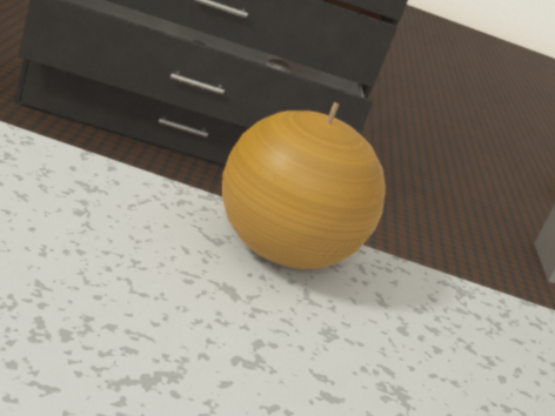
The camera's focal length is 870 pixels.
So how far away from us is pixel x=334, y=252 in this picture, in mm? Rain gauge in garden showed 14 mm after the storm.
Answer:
Around 406 mm
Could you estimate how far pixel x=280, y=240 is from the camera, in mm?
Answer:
Around 399 mm
